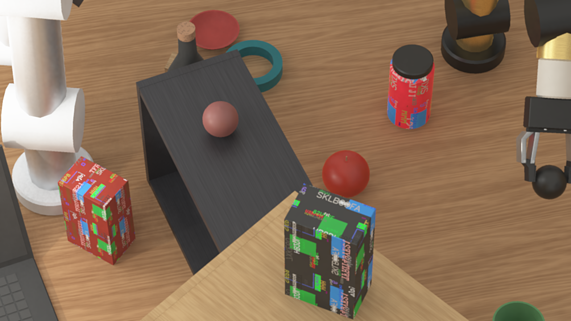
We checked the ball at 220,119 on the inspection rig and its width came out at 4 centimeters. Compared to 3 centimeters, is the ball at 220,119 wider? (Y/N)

Y

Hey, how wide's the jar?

approximately 5 centimeters

